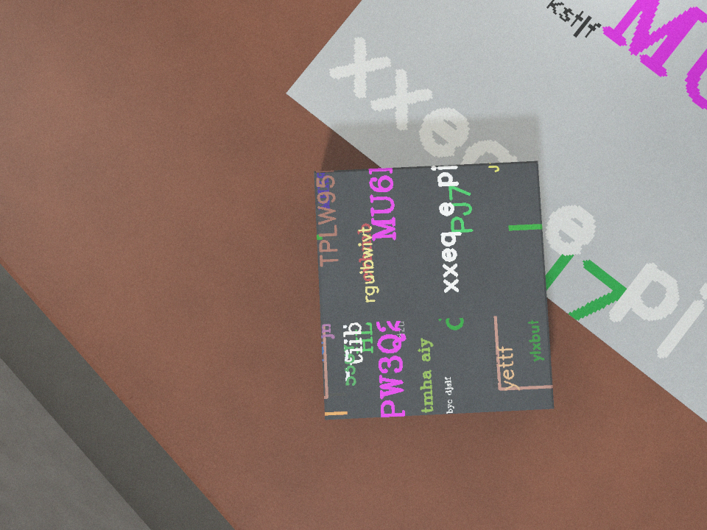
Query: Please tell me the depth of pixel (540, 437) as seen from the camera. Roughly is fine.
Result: about 35 cm
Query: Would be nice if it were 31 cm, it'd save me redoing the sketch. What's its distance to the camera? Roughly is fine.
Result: about 35 cm
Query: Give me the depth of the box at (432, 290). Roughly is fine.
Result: about 33 cm
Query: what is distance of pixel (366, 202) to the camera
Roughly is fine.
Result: about 33 cm
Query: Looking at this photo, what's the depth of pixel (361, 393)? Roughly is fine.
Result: about 32 cm
